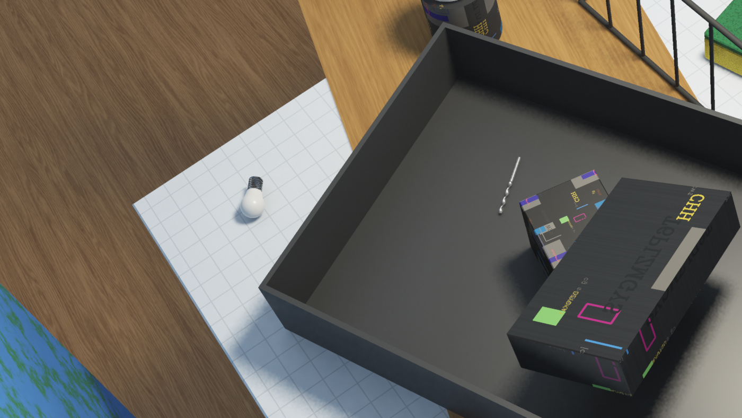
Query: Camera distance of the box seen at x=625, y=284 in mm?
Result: approx. 894 mm
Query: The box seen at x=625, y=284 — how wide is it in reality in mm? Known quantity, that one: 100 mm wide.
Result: 100 mm
